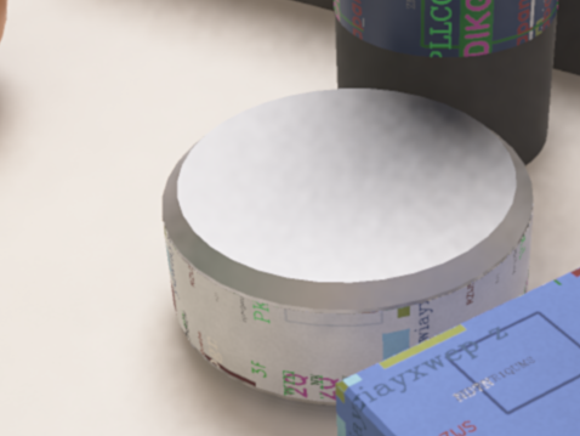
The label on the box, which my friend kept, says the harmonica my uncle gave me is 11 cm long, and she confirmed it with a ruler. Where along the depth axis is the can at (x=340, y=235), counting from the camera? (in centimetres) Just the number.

28.1

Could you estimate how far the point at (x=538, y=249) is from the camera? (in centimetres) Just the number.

33

